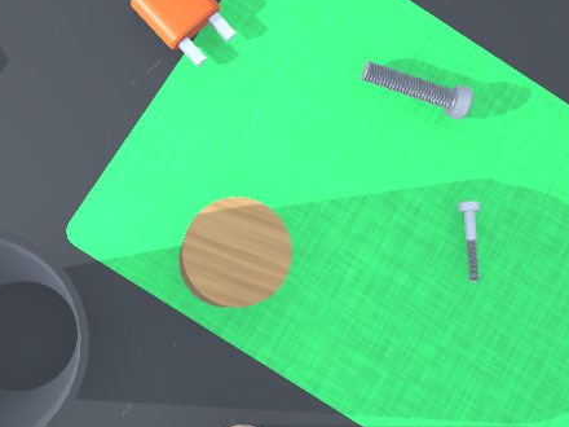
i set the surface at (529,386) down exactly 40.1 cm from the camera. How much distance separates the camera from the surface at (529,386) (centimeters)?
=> 40.1
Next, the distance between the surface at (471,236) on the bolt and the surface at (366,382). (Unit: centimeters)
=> 9.8
